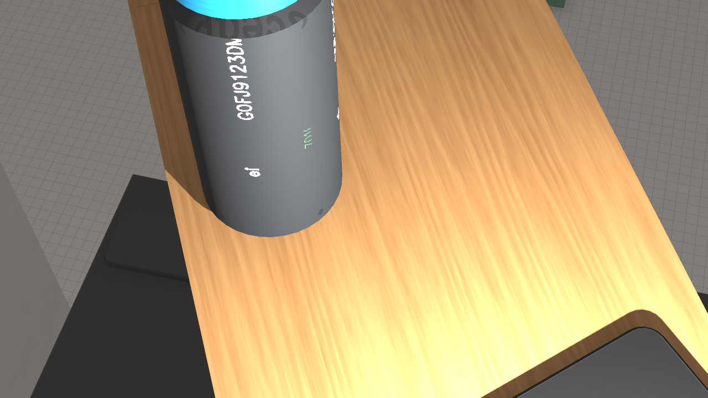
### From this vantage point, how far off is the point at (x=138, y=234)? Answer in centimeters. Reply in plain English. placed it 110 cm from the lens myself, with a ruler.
Measured from the camera, the point at (x=138, y=234) is 110 cm away.

